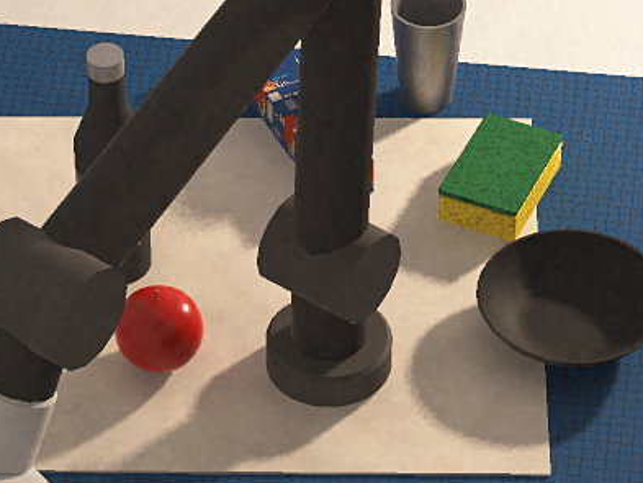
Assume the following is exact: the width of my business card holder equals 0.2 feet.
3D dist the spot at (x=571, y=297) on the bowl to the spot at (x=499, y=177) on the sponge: 0.4 feet
